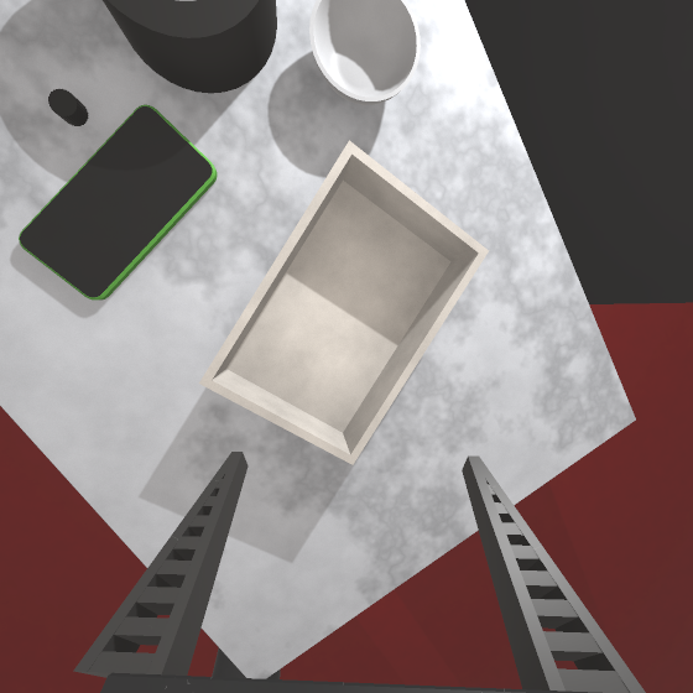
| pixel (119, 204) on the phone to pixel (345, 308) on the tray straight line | 19.1 cm |
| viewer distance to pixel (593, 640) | 7.5 cm |
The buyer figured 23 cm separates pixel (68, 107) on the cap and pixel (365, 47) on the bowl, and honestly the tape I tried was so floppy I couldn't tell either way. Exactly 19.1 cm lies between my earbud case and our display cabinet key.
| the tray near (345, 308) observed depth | 26.6 cm |
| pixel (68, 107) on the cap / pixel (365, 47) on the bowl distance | 22.7 cm |
